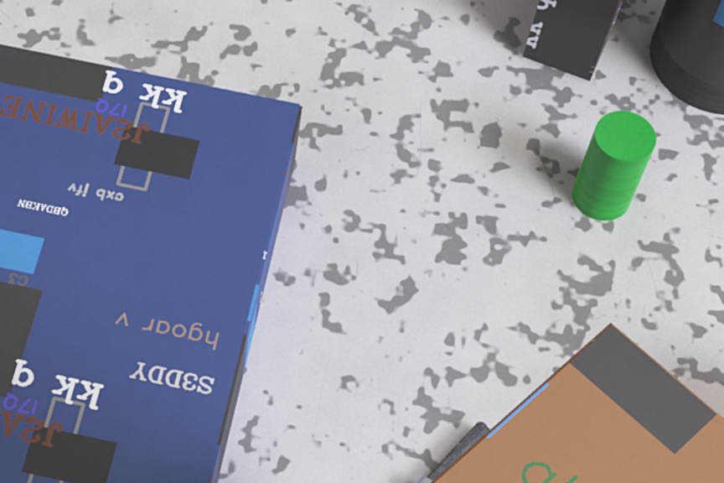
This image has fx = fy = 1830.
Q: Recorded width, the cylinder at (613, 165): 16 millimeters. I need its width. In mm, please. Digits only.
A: 16
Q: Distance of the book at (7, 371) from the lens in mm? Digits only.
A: 451
